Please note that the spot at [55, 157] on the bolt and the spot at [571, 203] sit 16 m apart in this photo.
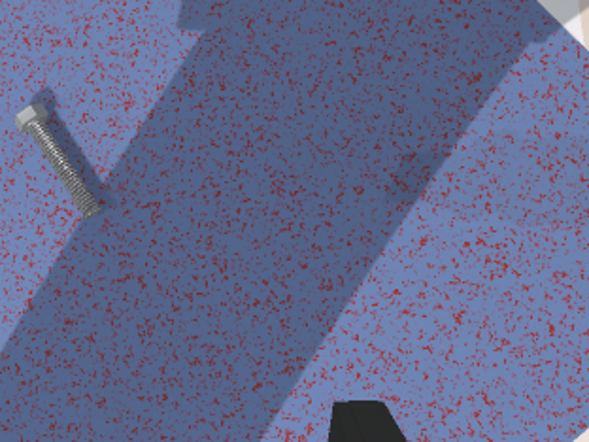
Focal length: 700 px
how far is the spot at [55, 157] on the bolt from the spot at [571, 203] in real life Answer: I think there's been a mix-up: it looks like 15.8 cm, not 16 m.
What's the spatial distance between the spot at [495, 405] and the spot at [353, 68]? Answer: It's about 11 cm.
